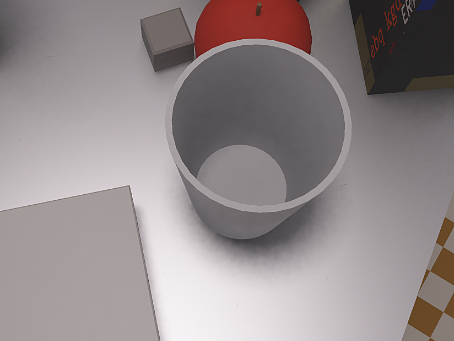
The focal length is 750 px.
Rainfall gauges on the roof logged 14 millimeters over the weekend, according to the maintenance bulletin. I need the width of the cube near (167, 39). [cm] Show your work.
Depth ≈ 44.2 cm
Edges: (145, 46), (189, 32)
Span in the image = √((189 - 145)² + (46 - 32)²) = 46 px
Physical span = depth · span in the image / focal length = 44.2 · 46 / 750 = 2.7 cm
